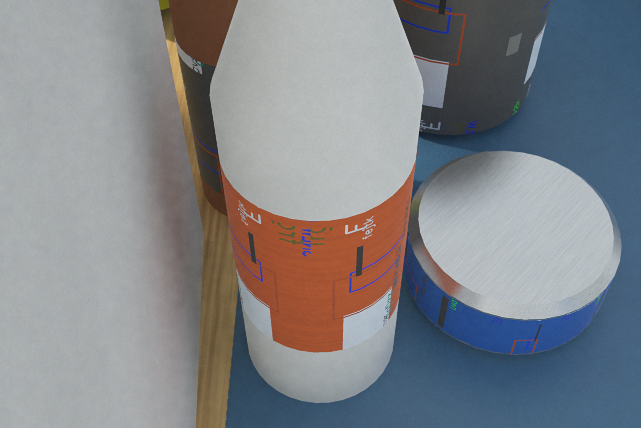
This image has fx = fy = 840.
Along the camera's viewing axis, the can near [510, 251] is 327 millimeters out.
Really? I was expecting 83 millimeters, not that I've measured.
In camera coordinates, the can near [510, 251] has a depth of 327 millimeters.
